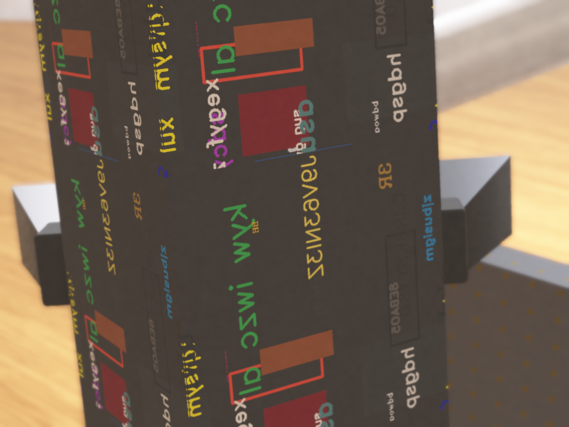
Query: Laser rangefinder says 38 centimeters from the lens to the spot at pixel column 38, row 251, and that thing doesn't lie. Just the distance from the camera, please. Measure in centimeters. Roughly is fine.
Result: 38
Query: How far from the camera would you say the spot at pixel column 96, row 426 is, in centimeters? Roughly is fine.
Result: 37
